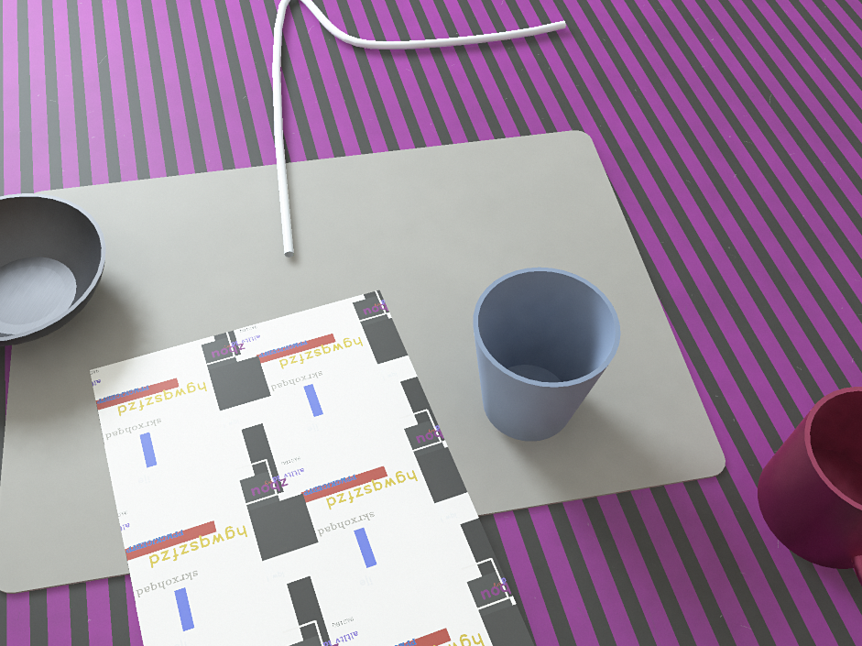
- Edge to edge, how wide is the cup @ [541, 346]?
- 8.4 centimeters.
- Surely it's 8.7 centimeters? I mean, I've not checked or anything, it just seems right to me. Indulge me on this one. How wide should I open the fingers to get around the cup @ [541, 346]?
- 8.4 centimeters.
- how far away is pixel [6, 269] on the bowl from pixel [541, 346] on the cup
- 39.3 centimeters.
